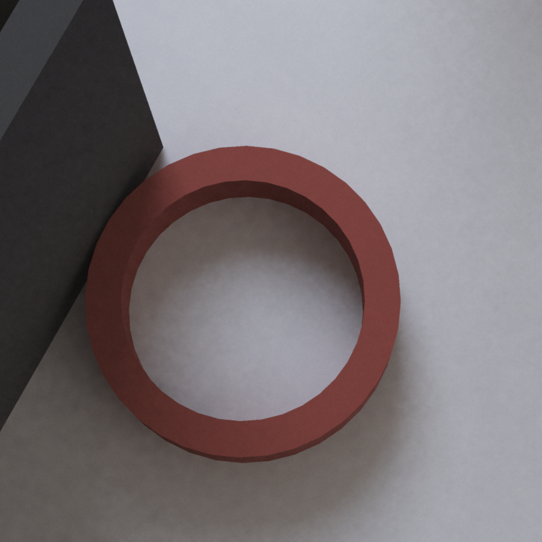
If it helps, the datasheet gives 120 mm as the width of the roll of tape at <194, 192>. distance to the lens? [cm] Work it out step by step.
Physical size = 12.0 cm (given)
Opposite edges: (133, 414), (355, 192)
Size in the image = sqrt((355 - 133)^2 + (414 - 192)^2) = 314 px
Focal length: about 1760 px
Distance from the camera = focal length * physical size / size in the image = 1760 * 12.0 / 314 = 67.3 cm
